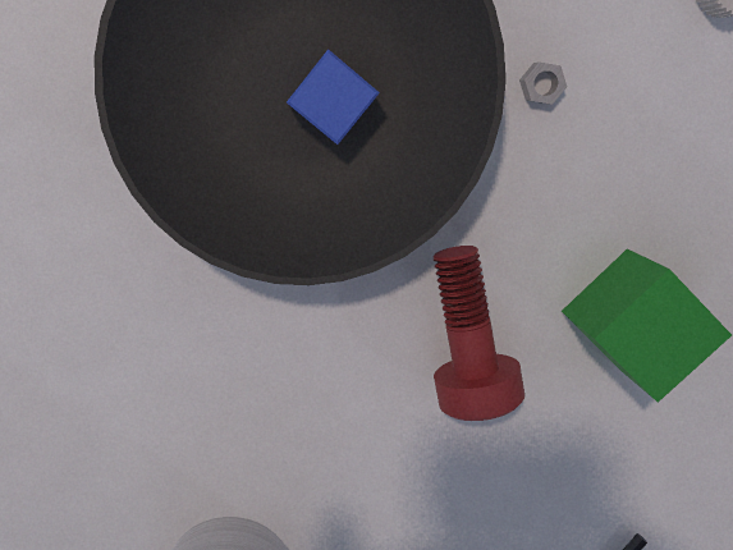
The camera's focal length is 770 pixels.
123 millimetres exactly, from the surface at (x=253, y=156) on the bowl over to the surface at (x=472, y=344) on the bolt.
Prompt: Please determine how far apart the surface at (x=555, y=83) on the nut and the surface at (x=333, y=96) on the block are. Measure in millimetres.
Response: 99 mm

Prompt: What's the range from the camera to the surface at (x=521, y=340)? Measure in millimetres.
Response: Depth: 364 mm.

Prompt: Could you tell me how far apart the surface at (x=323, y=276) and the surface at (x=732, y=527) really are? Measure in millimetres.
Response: It comes to 253 mm.

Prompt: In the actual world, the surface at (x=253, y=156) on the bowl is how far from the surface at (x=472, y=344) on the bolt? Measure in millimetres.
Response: The answer is 123 mm.

